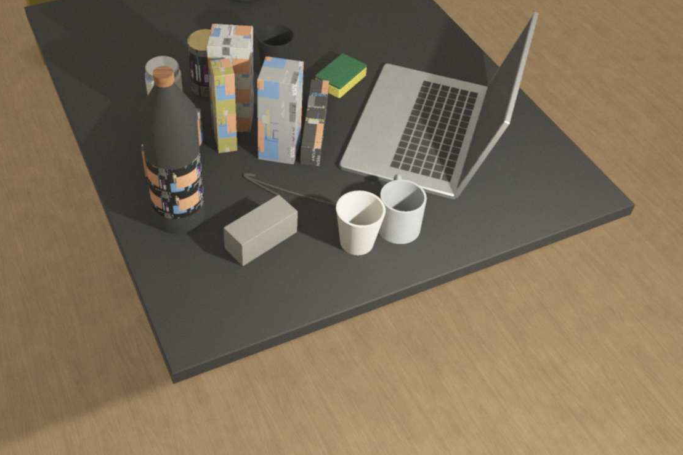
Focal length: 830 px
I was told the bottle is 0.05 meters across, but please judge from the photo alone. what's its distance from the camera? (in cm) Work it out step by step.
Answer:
Physical span ≈ 8.5 cm
Opposite edges: (144, 153), (199, 146)
Span in pixels = √((199 - 144)² + (153 - 146)²) = 55 px
Depth = focal length · physical span / span in pixels = 830 · 8.5 / 55 = 128.3 cm
